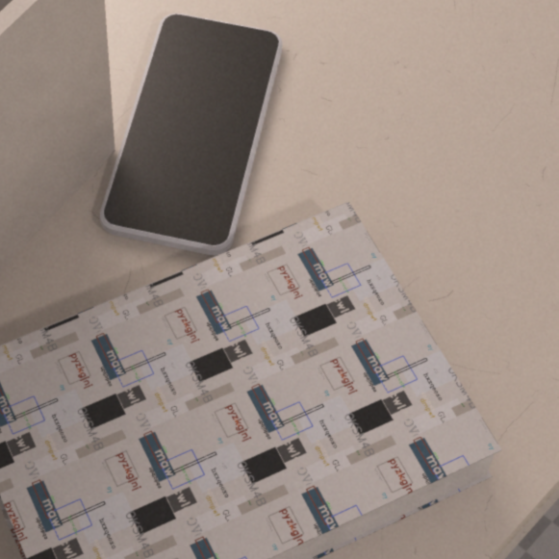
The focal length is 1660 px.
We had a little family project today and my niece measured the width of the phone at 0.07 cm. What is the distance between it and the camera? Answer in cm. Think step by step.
0.07 cm can't be right, so I'll go by the picture.
Physical span ≈ 6.9 cm
Opposite edges: (130, 116), (256, 149)
Apparent span = √((256 - 130)² + (149 - 116)²) = 130 px
Distance from the camera = focal length · physical span / apparent span = 1660 · 6.9 / 130 = 88.1 cm
